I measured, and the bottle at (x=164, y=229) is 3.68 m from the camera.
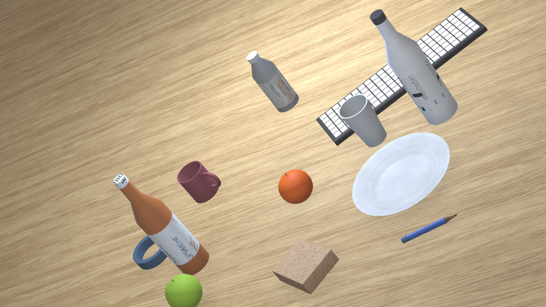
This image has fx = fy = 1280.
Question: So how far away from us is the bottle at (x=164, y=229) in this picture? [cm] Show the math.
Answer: Distance = 368.0 cm (from the question)
No estimate is needed, so the answer is 368.0 cm.
